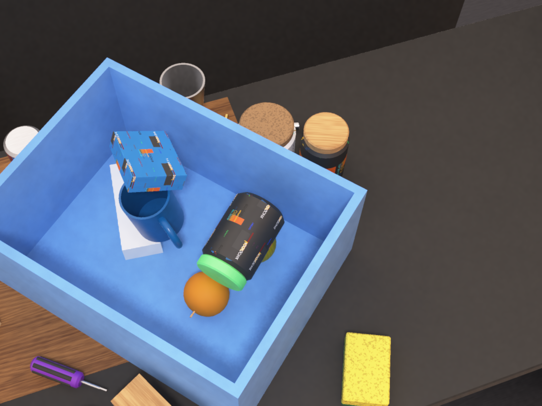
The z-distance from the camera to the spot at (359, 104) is 46.4in.
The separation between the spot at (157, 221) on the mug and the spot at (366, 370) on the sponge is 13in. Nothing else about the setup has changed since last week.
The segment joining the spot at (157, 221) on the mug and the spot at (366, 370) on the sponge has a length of 13in.
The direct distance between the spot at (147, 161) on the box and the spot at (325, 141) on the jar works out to 9.8in.
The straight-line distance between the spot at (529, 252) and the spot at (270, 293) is 15in.
